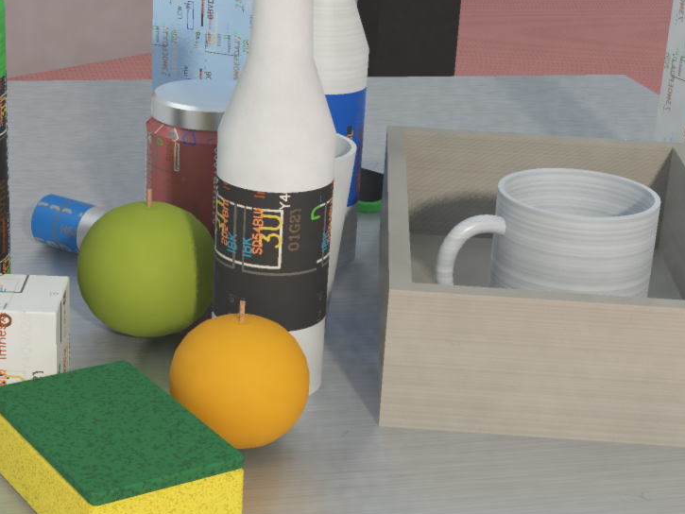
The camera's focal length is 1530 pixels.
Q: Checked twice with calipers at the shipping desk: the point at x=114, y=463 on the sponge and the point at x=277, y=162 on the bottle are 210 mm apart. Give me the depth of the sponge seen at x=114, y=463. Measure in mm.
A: 743
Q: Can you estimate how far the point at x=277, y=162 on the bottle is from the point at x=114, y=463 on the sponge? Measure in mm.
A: 210
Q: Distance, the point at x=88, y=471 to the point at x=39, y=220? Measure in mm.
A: 423
